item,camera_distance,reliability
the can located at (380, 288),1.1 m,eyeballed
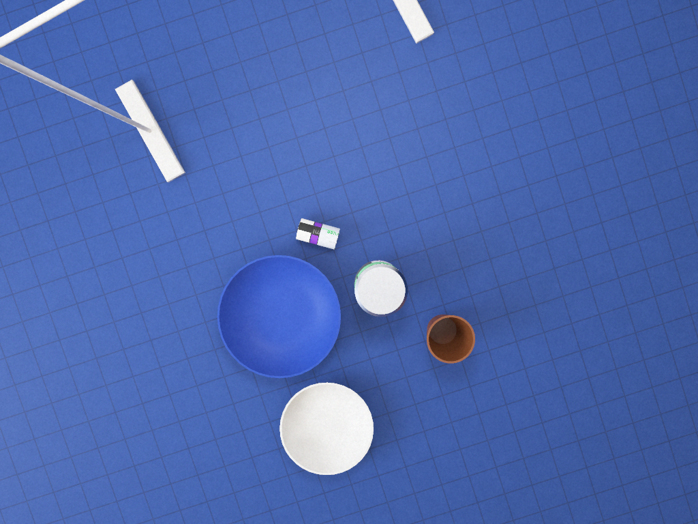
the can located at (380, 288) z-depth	0.9 m.
